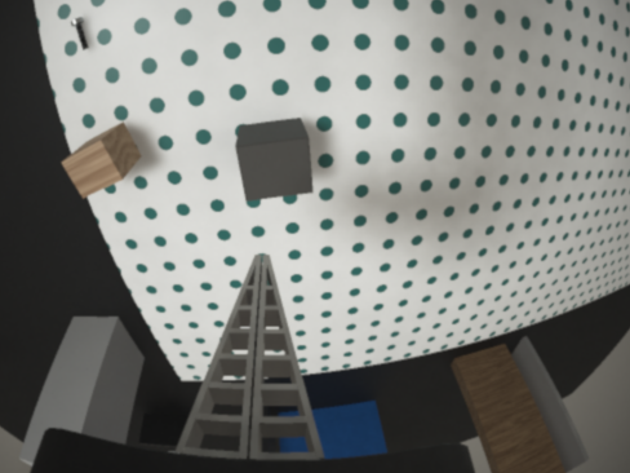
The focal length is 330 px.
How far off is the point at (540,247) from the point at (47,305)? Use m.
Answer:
Approximately 1.916 m.
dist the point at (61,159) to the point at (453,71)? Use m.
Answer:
Approximately 1.169 m.
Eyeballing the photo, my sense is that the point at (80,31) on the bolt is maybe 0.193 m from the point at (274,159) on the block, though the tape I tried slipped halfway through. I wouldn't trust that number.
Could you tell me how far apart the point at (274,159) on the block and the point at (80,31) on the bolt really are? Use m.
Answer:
Approximately 0.2 m.
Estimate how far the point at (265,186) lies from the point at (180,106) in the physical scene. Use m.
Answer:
Approximately 0.104 m.
